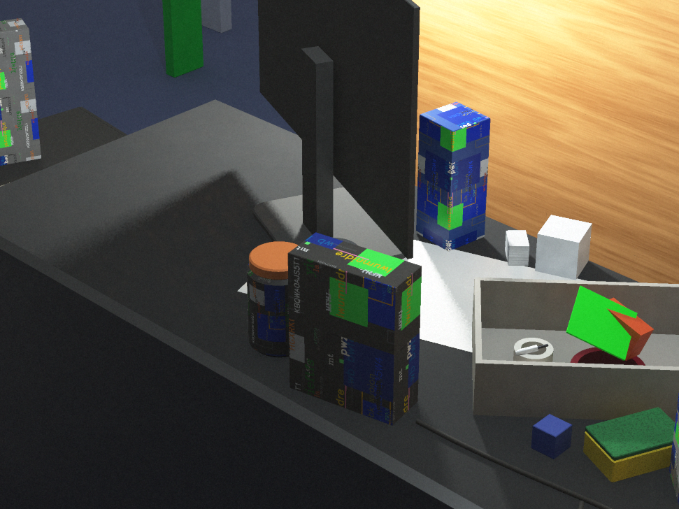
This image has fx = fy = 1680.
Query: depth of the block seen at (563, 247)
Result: 2.29 metres
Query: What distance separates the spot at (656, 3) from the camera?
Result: 2.55 metres
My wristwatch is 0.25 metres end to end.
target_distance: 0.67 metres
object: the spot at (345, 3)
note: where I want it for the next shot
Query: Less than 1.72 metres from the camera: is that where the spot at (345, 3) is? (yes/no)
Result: no
